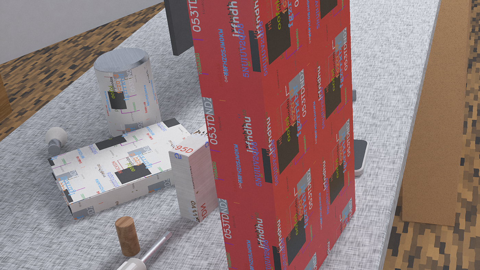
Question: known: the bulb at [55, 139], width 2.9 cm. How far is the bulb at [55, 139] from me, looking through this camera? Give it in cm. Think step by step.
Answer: Actual size ≈ 2.9 cm (from the question)
Opposite edges: (45, 140), (66, 140)
Size in pixels = 66 − 45 = 21 px
Focal length ≈ 650 px
Distance from the camera = focal length × actual size ÷ size in pixels = 650 × 2.9 ÷ 21 = 89.8 cm
